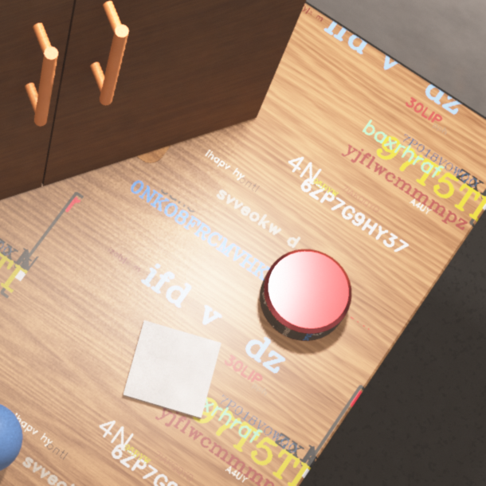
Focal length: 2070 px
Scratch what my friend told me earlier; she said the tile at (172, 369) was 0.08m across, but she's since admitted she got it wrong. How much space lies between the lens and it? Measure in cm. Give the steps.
Real span ≈ 7.7 cm
Opposite edges: (133, 358), (210, 380)
Span in pixels = sqrt((210 - 133)^2 + (380 - 358)^2) = 80 px
Depth = focal length * real span / span in pixels = 2070 * 7.7 / 80 = 199.2 cm
